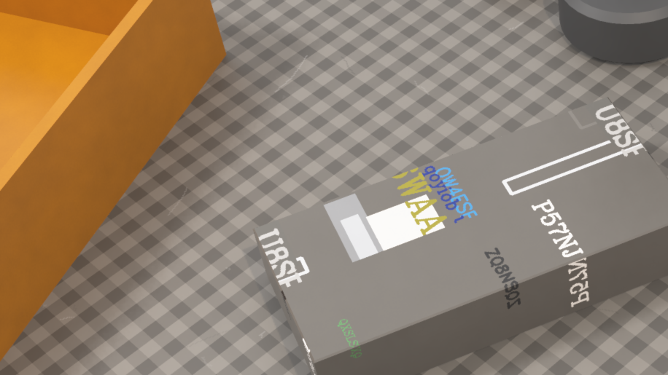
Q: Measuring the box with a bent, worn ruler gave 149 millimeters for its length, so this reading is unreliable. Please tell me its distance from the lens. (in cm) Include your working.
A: Real span ~ 19.1 cm
Edges: (288, 320), (663, 172)
Span in pixels = sqrt((663 - 288)**2 + (320 - 172)**2) = 403 px
Focal length ~ 1530 px
Depth = focal length * real span / span in pixels = 1530 * 19.1 / 403 = 72.5 cm
